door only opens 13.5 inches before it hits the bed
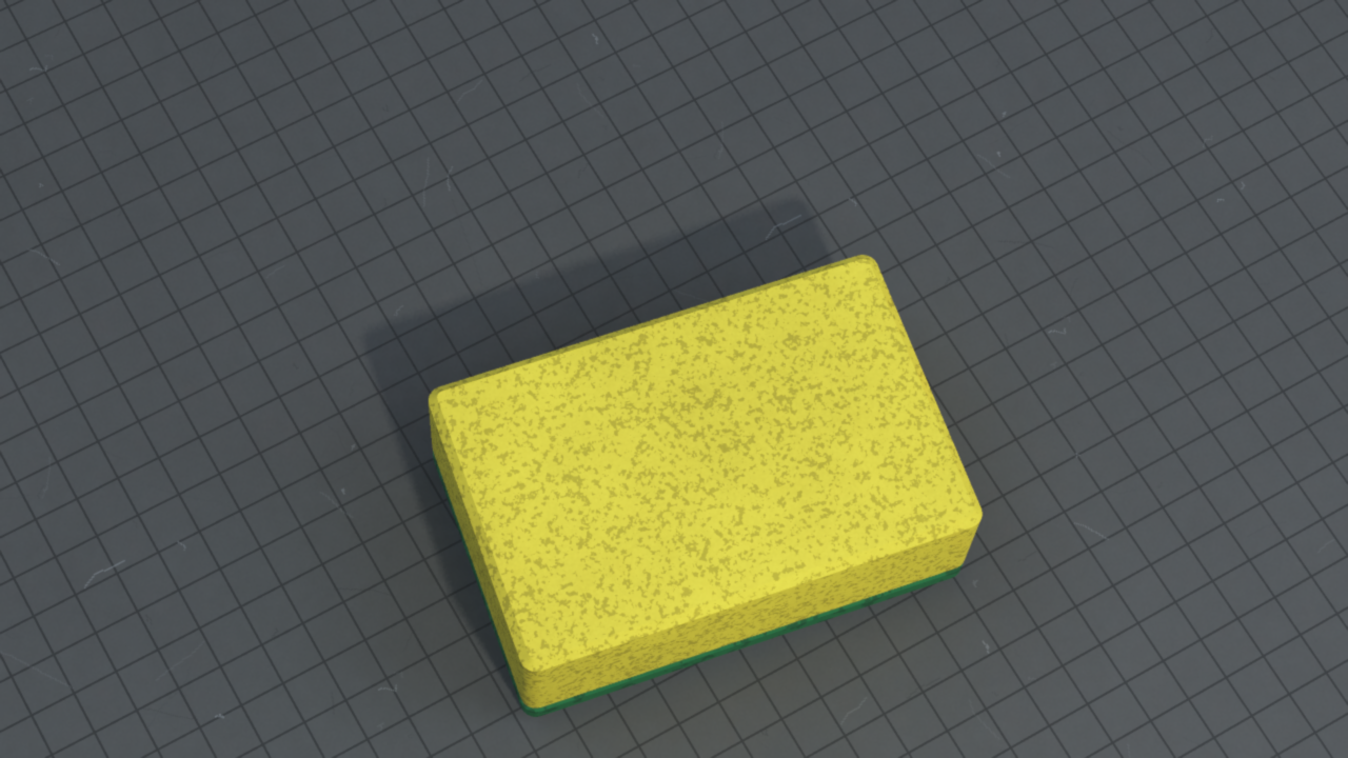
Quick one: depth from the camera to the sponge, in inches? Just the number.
25.7
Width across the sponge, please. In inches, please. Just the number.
3
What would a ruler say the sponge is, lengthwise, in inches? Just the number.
4.3
